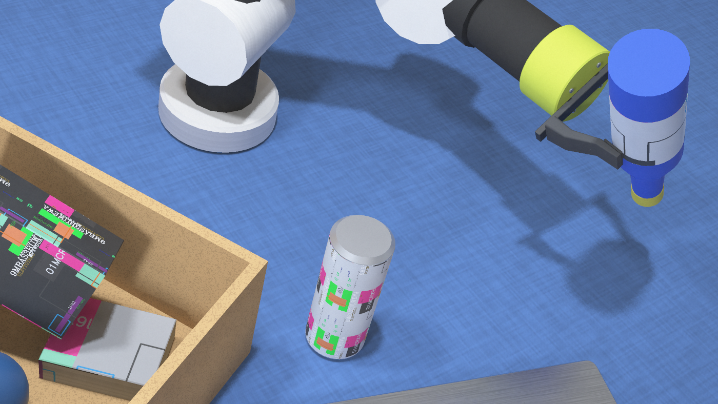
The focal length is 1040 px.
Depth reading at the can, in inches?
32.4
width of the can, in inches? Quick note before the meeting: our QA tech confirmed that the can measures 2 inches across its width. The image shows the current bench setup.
2
